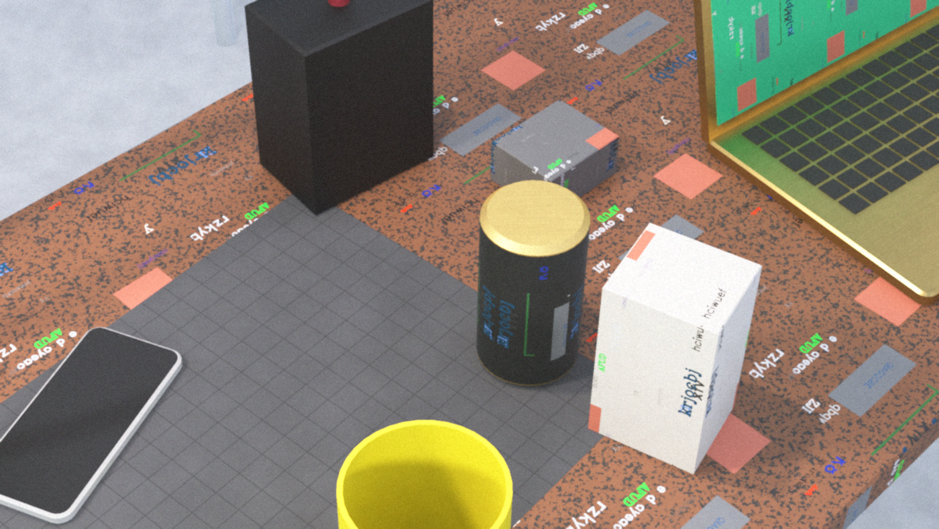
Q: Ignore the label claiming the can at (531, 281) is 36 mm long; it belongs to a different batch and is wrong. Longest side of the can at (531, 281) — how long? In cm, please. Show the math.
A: Depth ≈ 98.7 cm
Opposite edges: (529, 385), (536, 181)
Apparent size = √((536 - 529)² + (385 - 181)²) = 204 px
Focal length ≈ 1600 px
Physical size = depth · apparent size / focal length = 98.7 · 204 / 1600 = 12.6 cm
